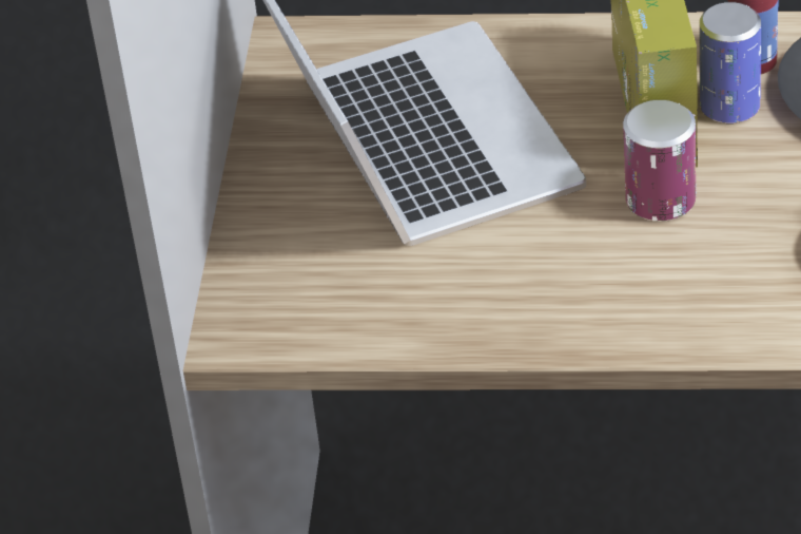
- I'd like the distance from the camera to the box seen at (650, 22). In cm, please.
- 267 cm
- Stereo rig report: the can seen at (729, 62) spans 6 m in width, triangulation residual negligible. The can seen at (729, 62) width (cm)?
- I think there's been a mix-up: it looks like 6 cm, not 6 m.
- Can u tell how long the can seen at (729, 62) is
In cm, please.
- 13 cm
